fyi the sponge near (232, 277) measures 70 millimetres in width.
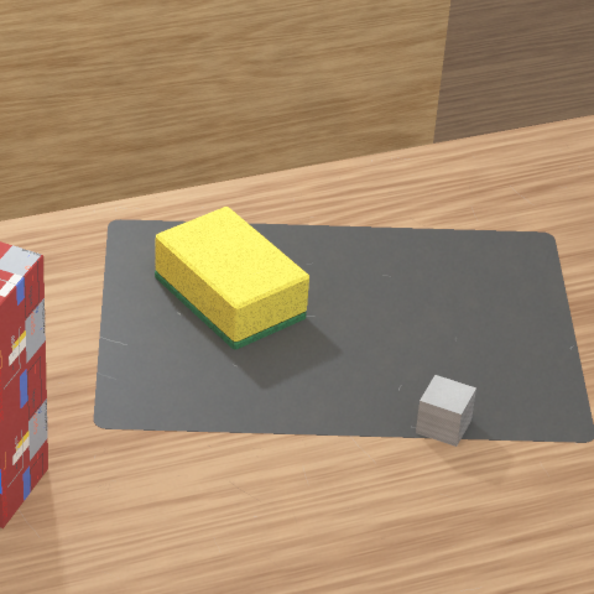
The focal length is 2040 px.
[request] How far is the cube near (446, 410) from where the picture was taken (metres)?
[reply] around 1.27 meters
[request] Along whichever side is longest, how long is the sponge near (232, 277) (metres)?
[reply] around 0.1 meters
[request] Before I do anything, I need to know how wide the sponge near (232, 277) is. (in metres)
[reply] 0.07 meters
